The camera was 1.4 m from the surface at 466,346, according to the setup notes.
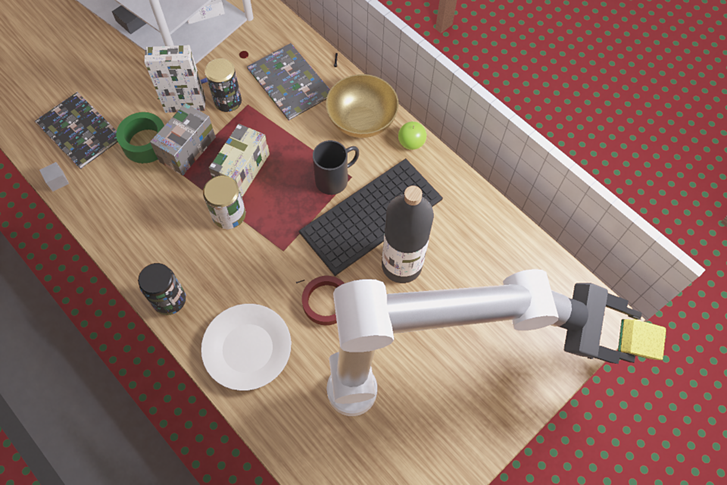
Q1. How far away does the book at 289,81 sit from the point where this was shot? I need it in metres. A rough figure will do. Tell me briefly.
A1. The depth is 1.7 m.

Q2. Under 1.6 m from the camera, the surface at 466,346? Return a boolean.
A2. true

